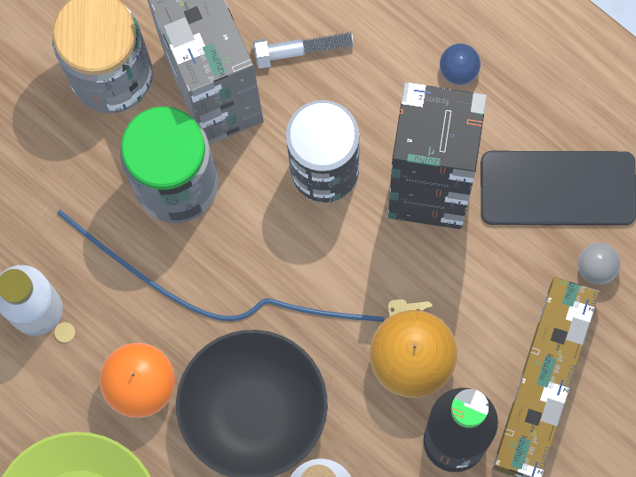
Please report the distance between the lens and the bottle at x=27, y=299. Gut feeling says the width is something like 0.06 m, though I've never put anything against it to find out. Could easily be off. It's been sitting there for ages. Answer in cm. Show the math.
Actual span ≈ 5.1 cm
Edge pixels: (8, 319), (47, 280)
Span in pixels = √((47 - 8)² + (319 - 280)²) = 55 px
Focal length ≈ 1780 px
Distance = focal length · actual span / span in pixels = 1780 · 5.1 / 55 = 165.1 cm
